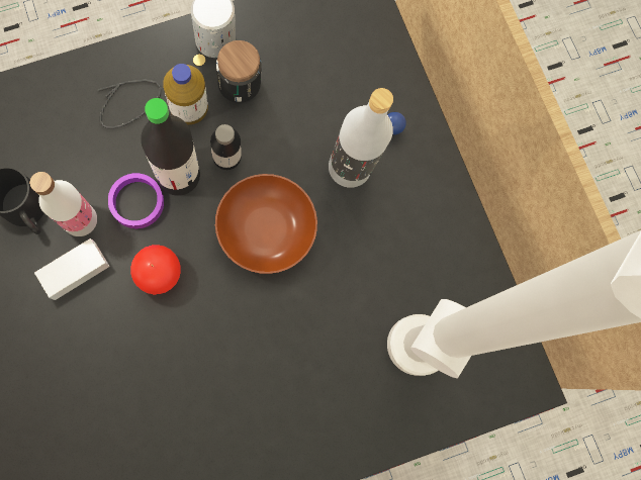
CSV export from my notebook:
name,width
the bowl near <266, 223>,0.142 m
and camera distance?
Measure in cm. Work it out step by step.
Actual span ≈ 14.2 cm (from the question)
Opposite edges: (215, 223), (316, 223)
Span in the image = 316 - 215 = 101 px
Focal length ≈ 690 px
Depth = focal length * actual span / span in the image = 690 * 14.2 / 101 = 97.0 cm
